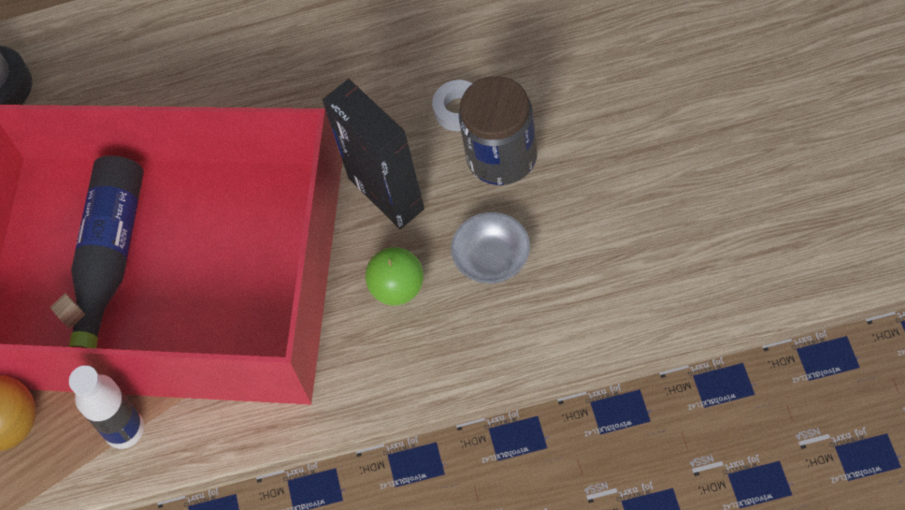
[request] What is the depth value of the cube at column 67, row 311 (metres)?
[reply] 1.73m
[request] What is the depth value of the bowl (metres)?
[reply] 1.75m
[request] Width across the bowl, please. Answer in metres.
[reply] 0.09m
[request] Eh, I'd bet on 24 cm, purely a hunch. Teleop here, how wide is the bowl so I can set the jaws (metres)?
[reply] 0.09m
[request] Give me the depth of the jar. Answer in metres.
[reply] 1.69m
